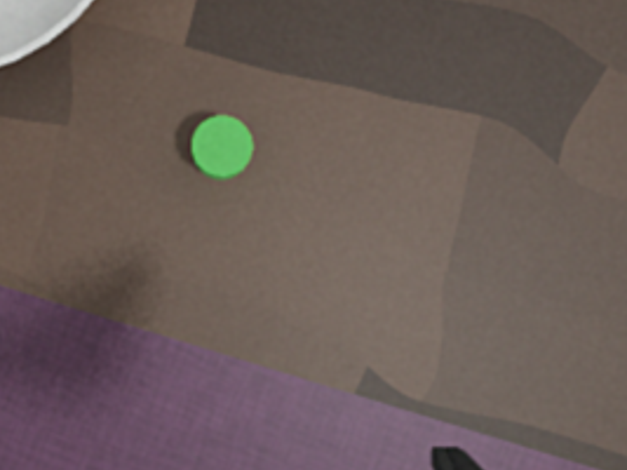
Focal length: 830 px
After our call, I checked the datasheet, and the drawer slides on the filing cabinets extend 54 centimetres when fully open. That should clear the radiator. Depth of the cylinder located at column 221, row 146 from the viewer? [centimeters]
33.4 centimetres
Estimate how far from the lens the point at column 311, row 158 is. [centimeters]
36 centimetres
